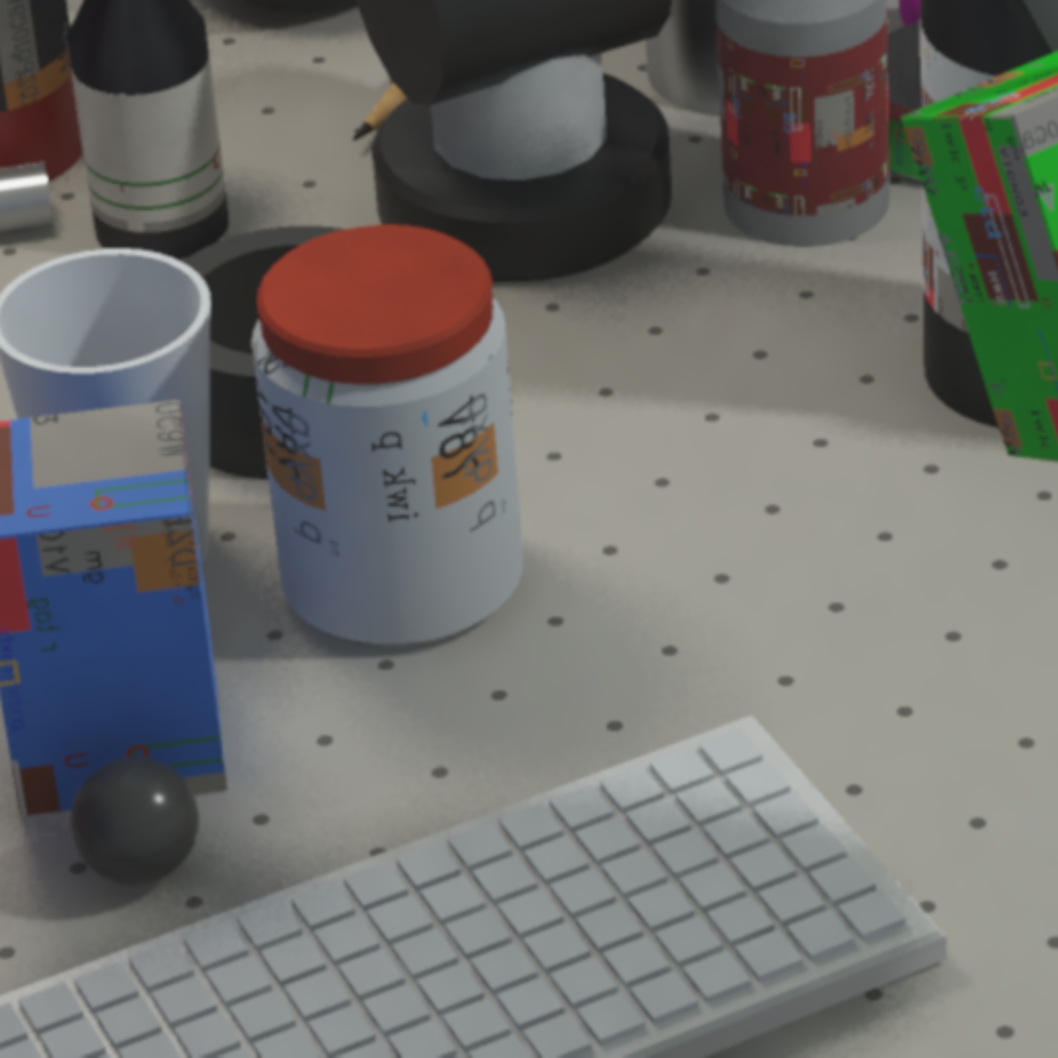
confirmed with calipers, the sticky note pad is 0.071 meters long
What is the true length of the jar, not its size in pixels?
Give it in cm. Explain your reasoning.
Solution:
Depth ≈ 151.6 cm
Edges: (366, 228), (415, 643)
Apparent span = √((415 - 366)² + (643 - 228)²) = 418 px
Focal length ≈ 4270 px
Real span = depth · apparent span / focal length = 151.6 · 418 / 4270 = 14.8 cm
